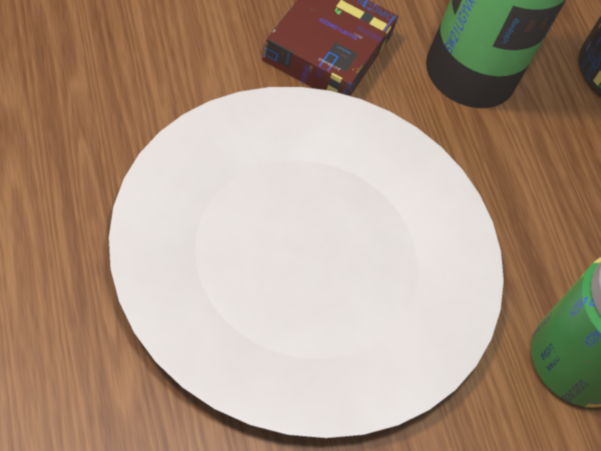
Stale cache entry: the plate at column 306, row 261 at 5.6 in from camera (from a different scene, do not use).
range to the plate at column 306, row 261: 26.4 in.
